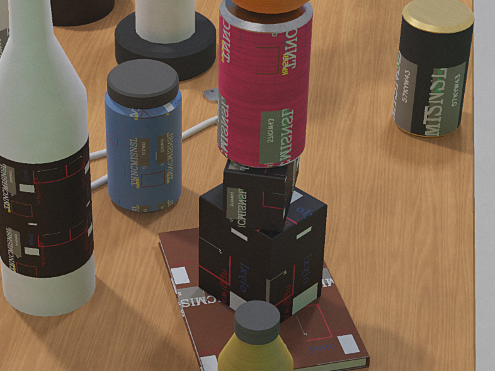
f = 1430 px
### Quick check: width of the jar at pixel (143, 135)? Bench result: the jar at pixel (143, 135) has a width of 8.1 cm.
8.1 cm.

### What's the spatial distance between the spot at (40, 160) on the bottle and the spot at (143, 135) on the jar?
20.5 cm.

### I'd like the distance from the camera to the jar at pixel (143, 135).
150.7 cm.

